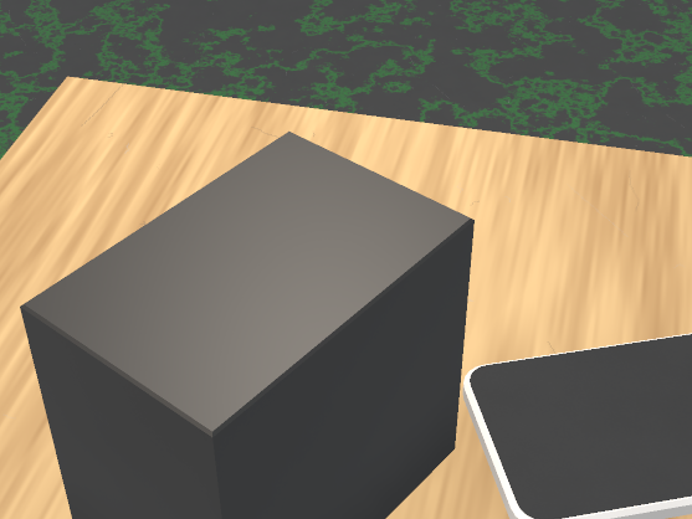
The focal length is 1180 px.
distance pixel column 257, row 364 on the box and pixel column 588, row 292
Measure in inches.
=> Approximately 8.1 inches.
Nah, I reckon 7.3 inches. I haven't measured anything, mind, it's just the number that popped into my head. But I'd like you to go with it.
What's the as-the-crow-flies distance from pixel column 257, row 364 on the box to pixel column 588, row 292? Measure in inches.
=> Roughly 8.1 inches.
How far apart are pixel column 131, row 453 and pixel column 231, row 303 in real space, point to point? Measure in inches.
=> About 1.9 inches apart.
